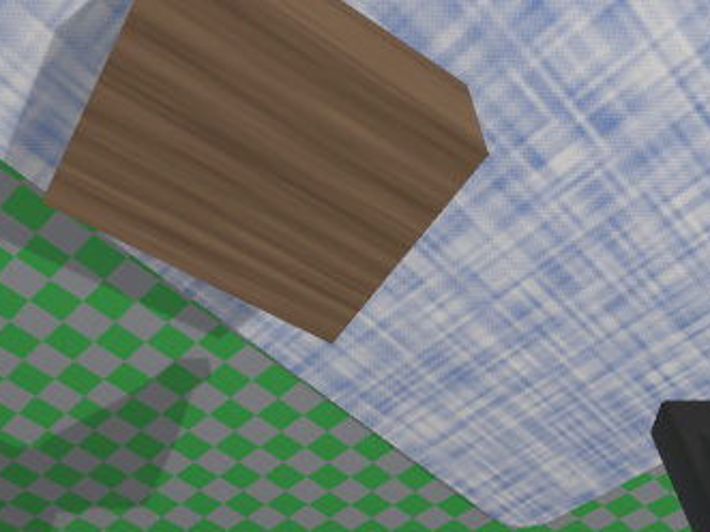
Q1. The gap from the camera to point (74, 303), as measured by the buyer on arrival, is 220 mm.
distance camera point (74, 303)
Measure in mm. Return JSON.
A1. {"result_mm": 220}

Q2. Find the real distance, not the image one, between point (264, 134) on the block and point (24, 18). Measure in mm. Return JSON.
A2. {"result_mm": 73}

